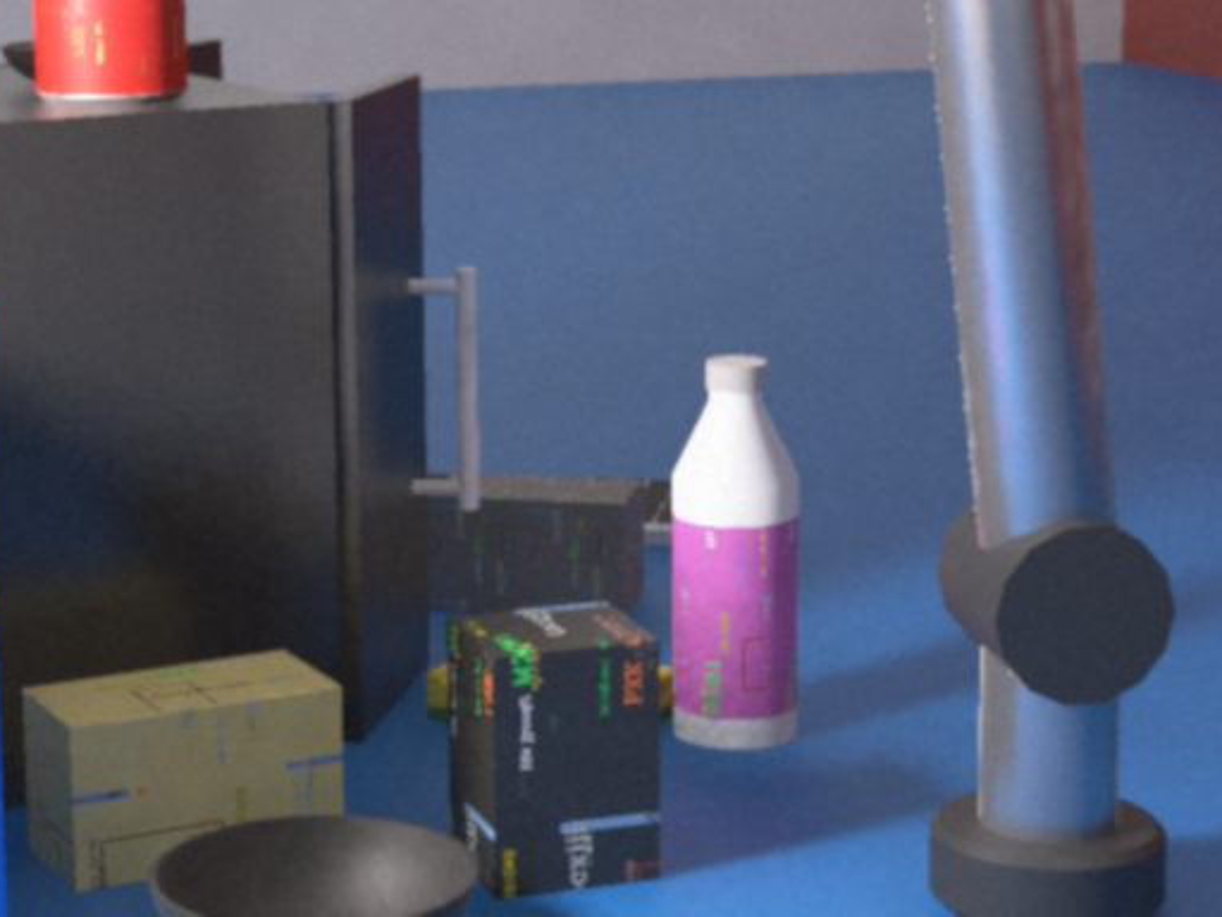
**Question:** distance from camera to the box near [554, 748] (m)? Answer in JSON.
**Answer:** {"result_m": 1.3}

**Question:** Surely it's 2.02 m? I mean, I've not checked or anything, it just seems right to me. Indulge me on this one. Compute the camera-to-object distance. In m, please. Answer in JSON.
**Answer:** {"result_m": 1.3}

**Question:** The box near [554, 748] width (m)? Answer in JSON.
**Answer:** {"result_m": 0.1}

